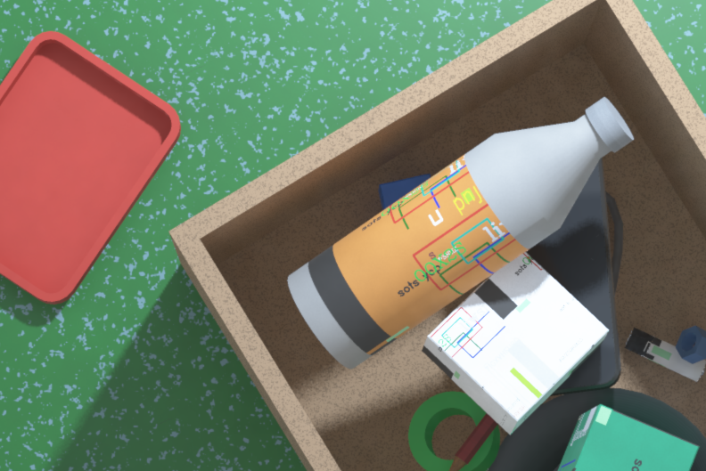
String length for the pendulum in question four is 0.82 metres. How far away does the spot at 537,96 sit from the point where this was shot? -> Roughly 2.29 metres
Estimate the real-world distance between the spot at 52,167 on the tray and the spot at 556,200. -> Roughly 0.36 metres
